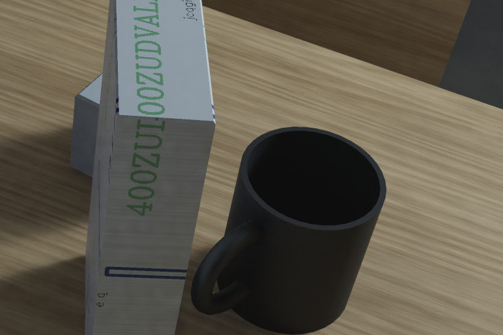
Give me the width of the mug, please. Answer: 2.6 inches
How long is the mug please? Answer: 4 inches
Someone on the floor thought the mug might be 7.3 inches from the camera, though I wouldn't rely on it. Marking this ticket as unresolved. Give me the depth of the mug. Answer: 20 inches
